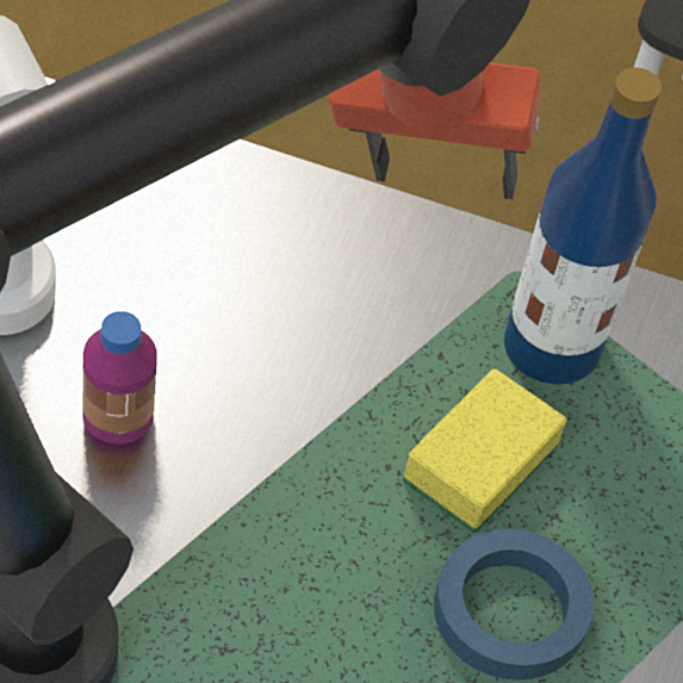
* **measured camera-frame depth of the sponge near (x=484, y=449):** 1.6 m
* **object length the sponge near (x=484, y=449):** 0.1 m
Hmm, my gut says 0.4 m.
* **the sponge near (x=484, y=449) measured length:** 0.1 m
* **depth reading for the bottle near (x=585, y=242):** 1.5 m
